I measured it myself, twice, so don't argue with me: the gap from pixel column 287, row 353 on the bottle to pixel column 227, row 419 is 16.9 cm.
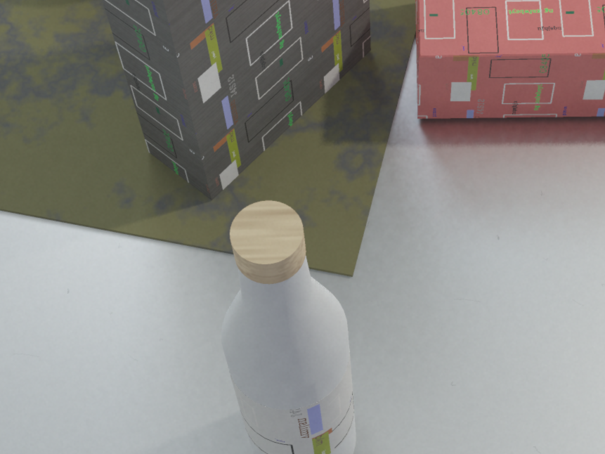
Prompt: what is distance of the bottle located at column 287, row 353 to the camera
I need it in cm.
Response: 54.7 cm

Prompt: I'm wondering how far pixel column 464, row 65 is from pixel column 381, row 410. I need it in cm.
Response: 21.3 cm

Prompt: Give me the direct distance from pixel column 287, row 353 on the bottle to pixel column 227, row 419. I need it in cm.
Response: 16.9 cm

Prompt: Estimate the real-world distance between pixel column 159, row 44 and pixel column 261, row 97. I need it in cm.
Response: 10.6 cm

